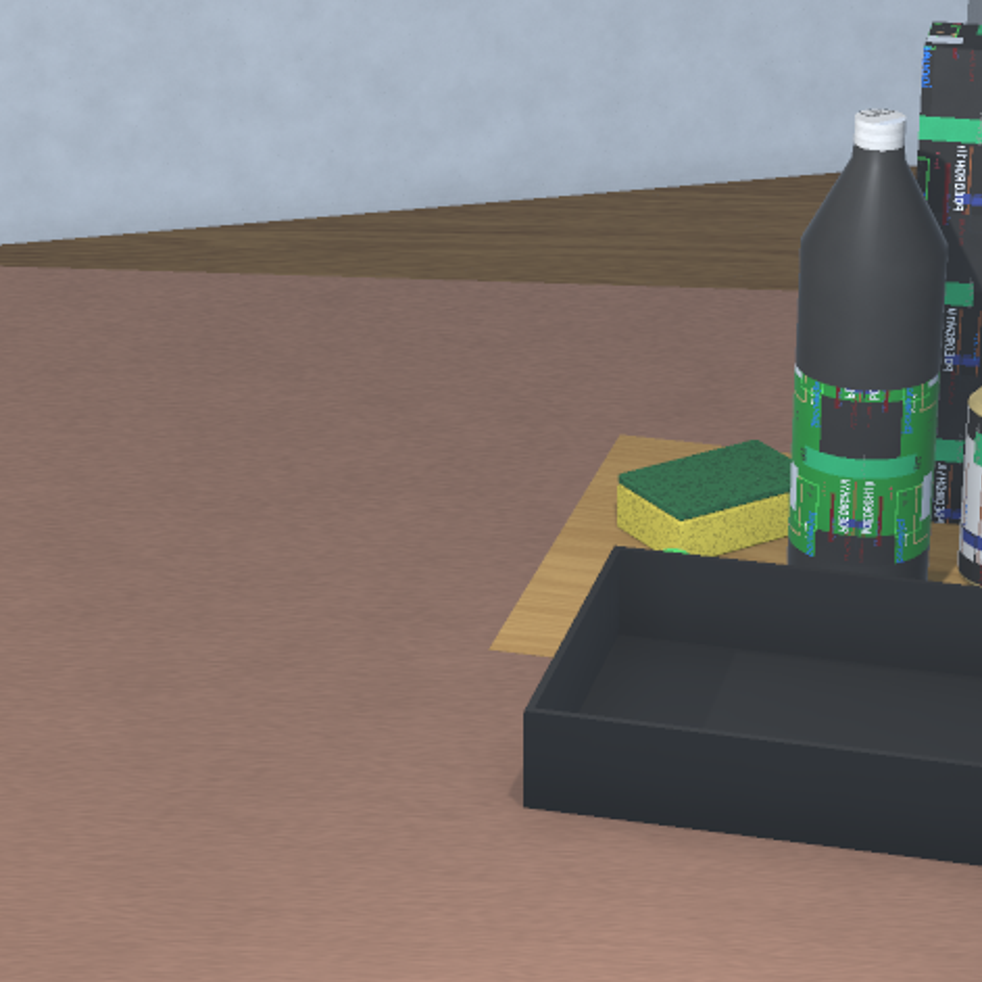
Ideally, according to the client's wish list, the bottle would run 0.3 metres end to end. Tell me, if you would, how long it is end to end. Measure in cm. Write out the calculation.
Distance from the camera ~ 198.8 cm
Endpoints: (854, 570), (882, 108)
Apparent size = sqrt((882 - 854)**2 + (570 - 108)**2) = 463 px
Focal length ~ 3340 px
Physical size = distance from the camera * apparent size / focal length = 198.8 * 463 / 3340 = 27.6 cm
